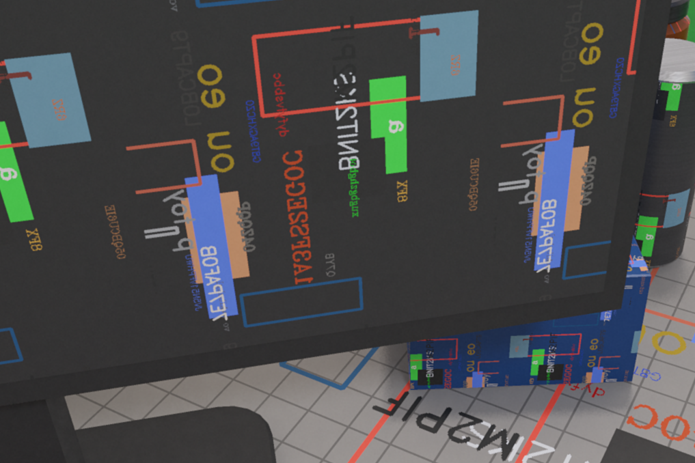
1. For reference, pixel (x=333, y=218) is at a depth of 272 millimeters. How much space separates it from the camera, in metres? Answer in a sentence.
The distance between the lens and pixel (x=333, y=218) is 0.272 meters.
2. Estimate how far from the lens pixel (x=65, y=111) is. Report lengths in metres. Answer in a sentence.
The camera is separated from pixel (x=65, y=111) by 0.239 meters.
